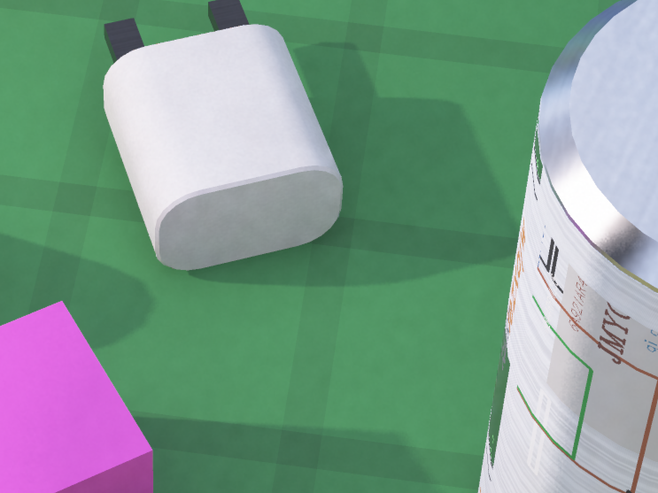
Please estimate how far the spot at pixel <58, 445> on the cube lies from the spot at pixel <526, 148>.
Approx. 13.6 centimetres.
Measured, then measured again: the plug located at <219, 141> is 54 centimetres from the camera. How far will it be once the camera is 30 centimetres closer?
24 centimetres.
